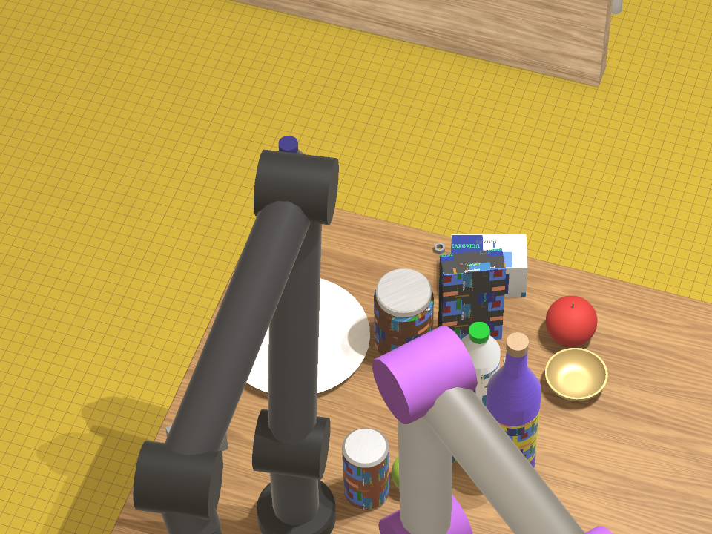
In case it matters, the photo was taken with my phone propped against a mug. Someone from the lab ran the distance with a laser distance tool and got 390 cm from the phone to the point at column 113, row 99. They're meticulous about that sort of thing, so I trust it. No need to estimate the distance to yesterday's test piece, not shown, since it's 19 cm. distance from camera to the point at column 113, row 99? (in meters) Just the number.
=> 3.9
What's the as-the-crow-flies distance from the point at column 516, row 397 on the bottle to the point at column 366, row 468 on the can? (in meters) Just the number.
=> 0.19
